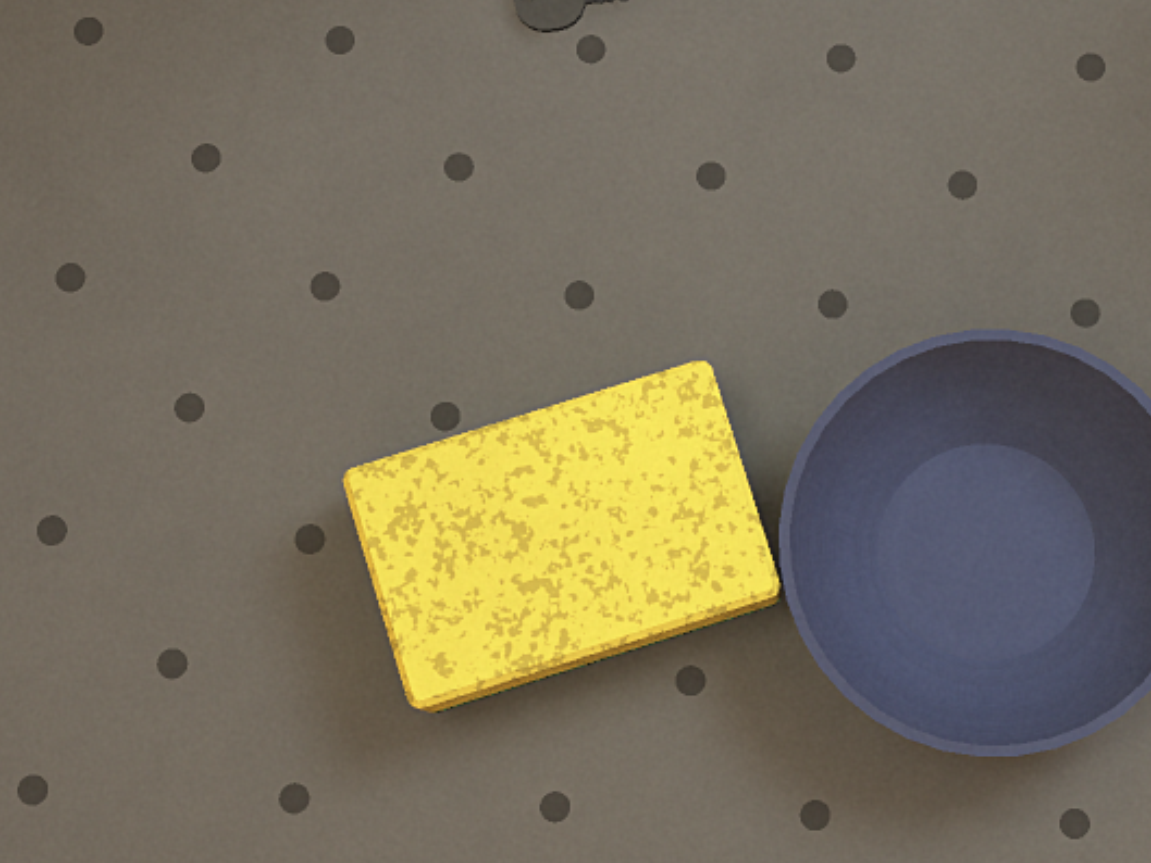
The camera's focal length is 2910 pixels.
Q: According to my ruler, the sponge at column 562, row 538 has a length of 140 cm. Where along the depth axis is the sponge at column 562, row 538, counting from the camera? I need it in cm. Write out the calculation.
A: 140 cm can't be right, so I'll go by the picture.
Physical span ≈ 10.5 cm
Opposite edges: (377, 596), (744, 480)
Span in the image = √((744 - 377)² + (596 - 480)²) = 385 px
Depth = focal length × physical span / span in the image = 2910 × 10.5 / 385 = 79.4 cm
